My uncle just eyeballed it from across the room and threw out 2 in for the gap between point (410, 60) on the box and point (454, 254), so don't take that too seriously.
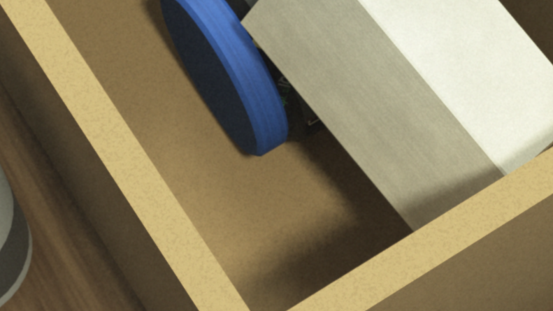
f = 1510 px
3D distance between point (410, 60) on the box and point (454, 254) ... 3 in.
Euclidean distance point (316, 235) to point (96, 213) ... 4 in.
